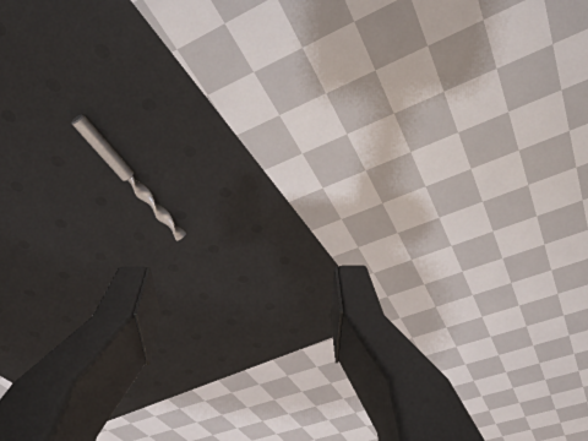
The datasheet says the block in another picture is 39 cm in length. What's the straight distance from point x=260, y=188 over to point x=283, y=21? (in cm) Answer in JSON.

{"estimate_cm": 8.4}

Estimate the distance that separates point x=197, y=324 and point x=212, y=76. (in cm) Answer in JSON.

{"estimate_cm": 16.8}

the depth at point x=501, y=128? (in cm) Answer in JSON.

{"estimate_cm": 24}

